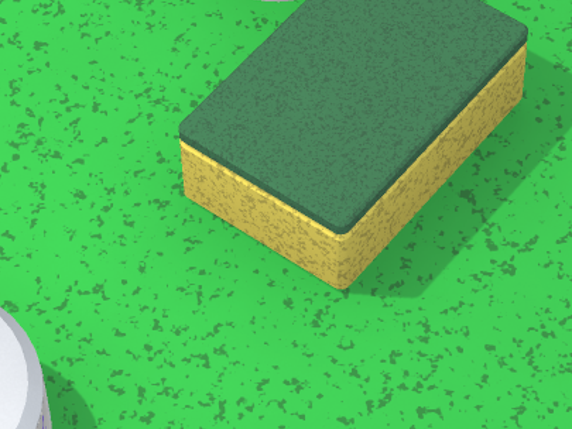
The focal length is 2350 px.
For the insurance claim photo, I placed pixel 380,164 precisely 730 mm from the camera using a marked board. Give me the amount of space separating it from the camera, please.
730 mm
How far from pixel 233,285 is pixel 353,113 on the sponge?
67 mm
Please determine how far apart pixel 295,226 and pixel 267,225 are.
14 mm
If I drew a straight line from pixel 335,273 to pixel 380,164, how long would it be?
37 mm
